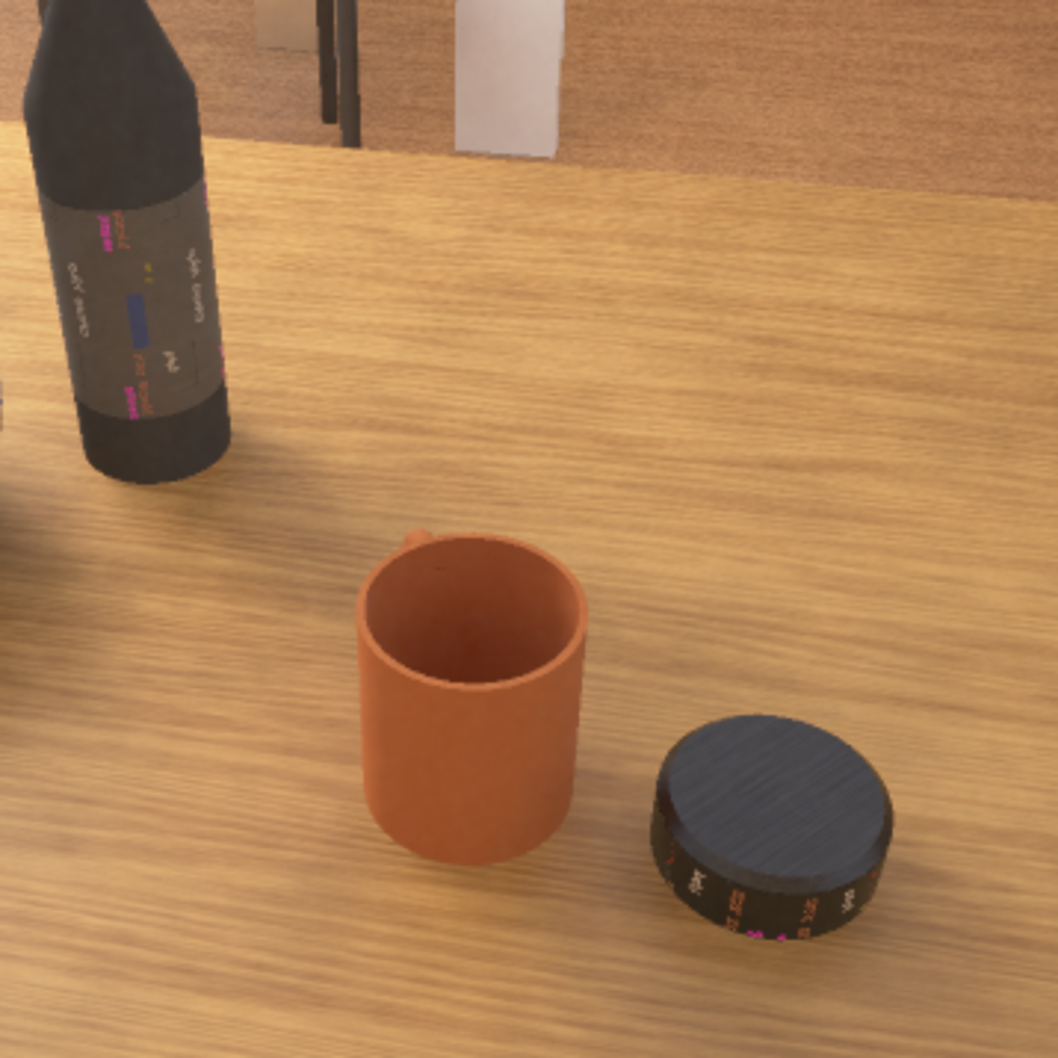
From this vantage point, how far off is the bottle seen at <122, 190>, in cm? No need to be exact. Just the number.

67

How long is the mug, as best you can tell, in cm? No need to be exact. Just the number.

12

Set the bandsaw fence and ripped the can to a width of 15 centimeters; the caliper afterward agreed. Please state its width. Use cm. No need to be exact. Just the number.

15

